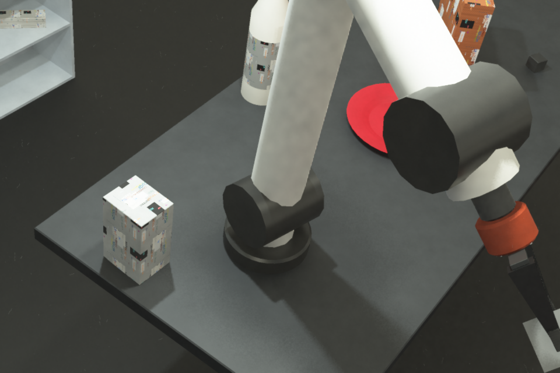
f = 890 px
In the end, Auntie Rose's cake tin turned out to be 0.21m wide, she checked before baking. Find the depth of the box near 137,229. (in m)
Around 1.288m

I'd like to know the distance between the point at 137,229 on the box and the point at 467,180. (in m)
Around 0.538m

